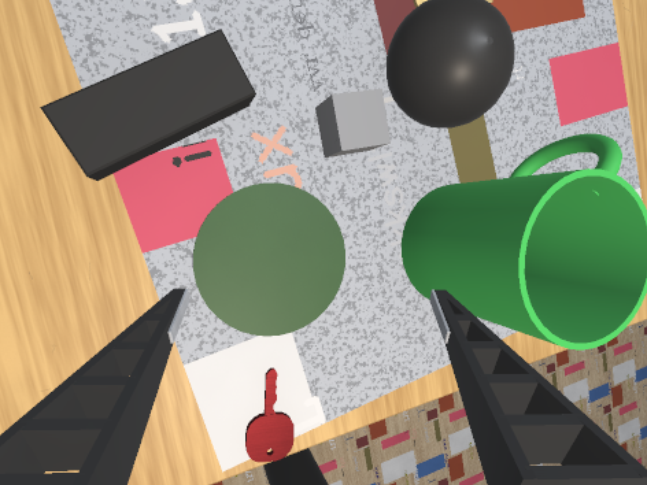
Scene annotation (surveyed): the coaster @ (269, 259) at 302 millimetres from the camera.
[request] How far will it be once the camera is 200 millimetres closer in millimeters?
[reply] 102 millimetres
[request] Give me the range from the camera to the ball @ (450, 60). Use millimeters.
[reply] 256 millimetres
